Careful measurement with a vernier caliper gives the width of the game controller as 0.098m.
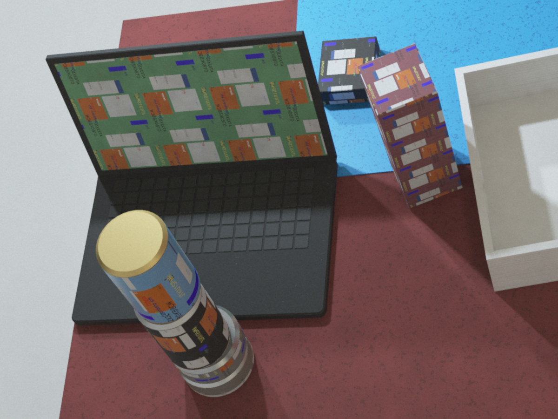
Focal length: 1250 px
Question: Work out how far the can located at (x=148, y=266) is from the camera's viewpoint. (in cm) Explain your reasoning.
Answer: Physical size ~ 7.2 cm
Edge pixels: (117, 287), (179, 246)
Size in the image = sqrt((179 - 117)**2 + (287 - 246)**2) = 74 px
Distance from the camera = focal length * physical size / size in the image = 1250 * 7.2 / 74 = 121.6 cm
